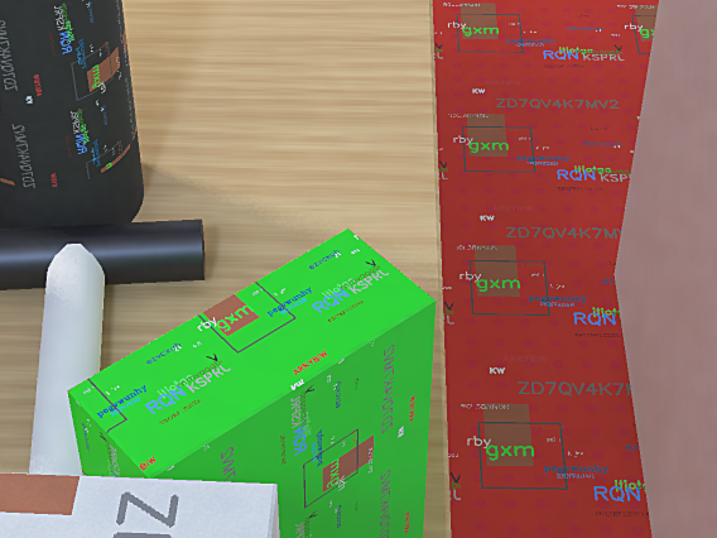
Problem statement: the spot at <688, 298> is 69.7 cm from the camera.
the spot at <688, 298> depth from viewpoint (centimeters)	69.7
